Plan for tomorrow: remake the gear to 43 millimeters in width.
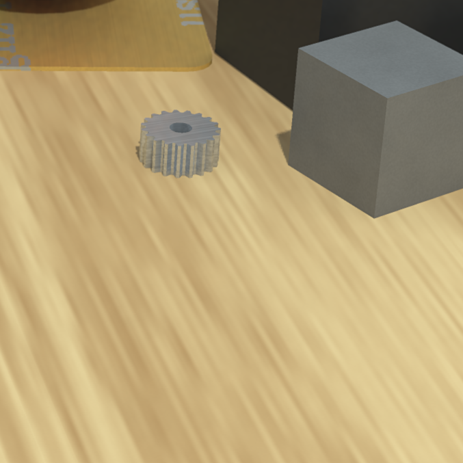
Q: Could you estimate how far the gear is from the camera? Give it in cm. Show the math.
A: Real size ≈ 2.4 cm
Endpoints: (140, 141), (219, 146)
Apparent size = √((219 - 140)² + (146 - 141)²) = 79 px
Focal length ≈ 2260 px
Depth = focal length × real size / apparent size = 2260 × 2.4 / 79 = 68.7 cm
